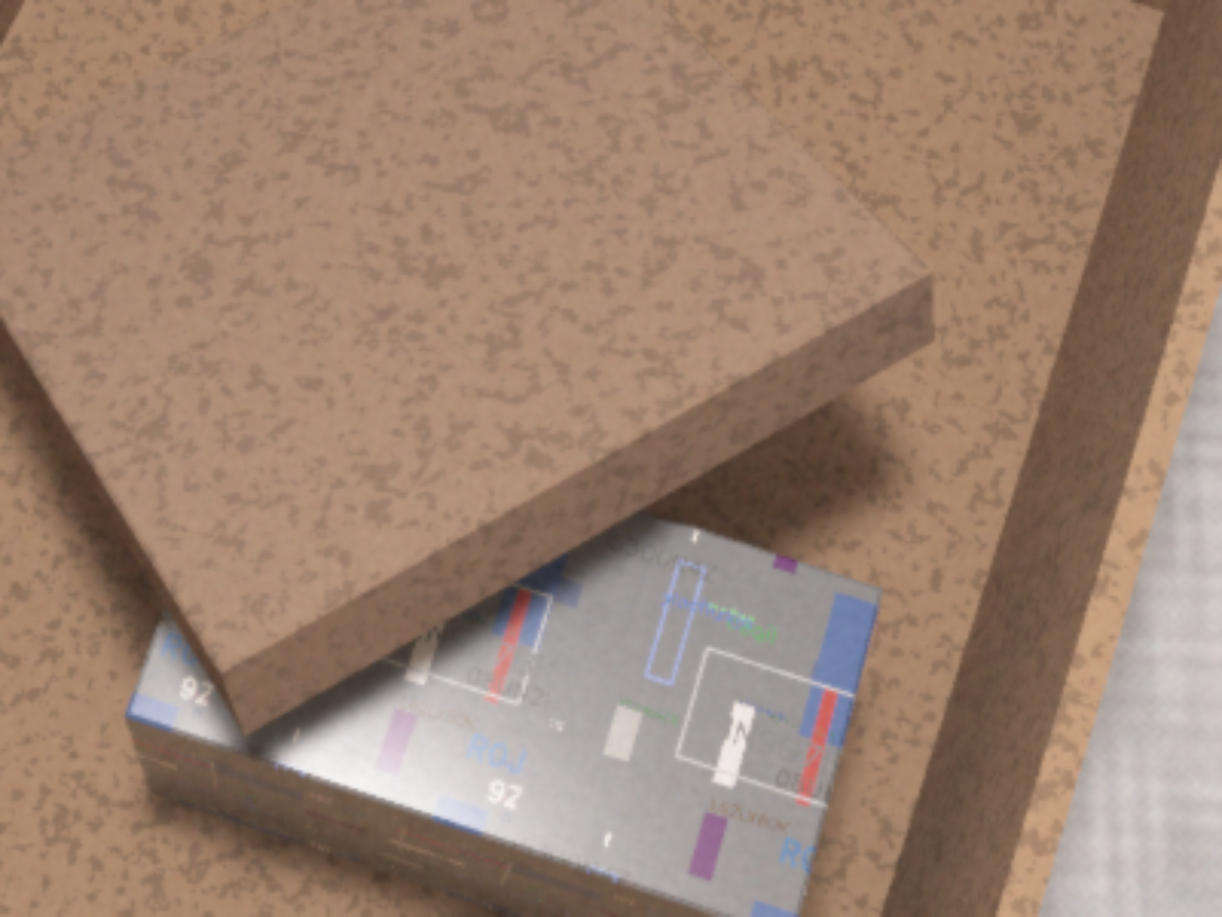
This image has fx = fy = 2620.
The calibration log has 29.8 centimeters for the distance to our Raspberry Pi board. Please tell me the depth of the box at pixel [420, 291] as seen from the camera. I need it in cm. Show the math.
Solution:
Real span ≈ 14.1 cm
Edges: (80, 463), (740, 85)
Span in the image = sqrt((740 - 80)^2 + (463 - 85)^2) = 761 px
Distance from the camera = focal length * real span / span in the image = 2620 * 14.1 / 761 = 48.5 cm
